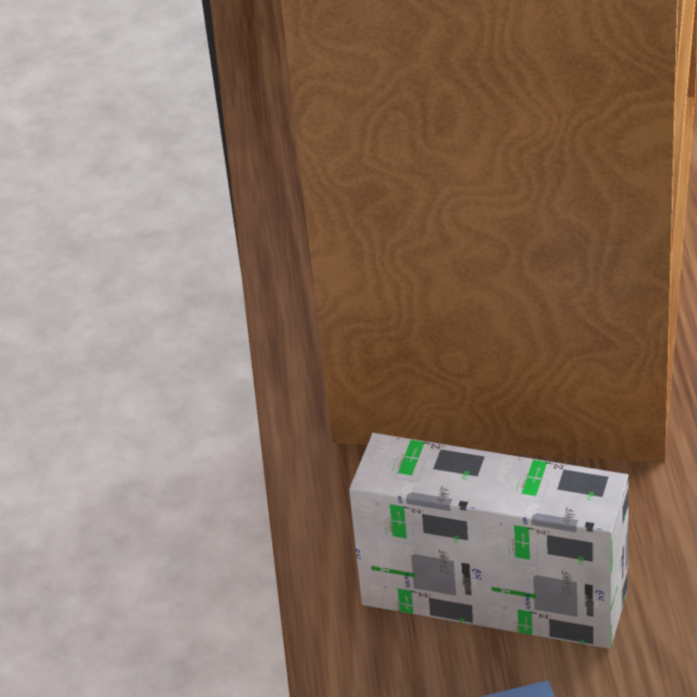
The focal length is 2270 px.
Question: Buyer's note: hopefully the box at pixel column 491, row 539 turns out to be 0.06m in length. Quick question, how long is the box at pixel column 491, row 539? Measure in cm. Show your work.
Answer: Distance from the camera ≈ 167.6 cm
Edge pixels: (352, 517), (626, 562)
Size in pixels = √((626 − 352)² + (562 − 517)²) = 278 px
Real size = distance from the camera × size in pixels ÷ focal length = 167.6 × 278 ÷ 2270 = 20.5 cm
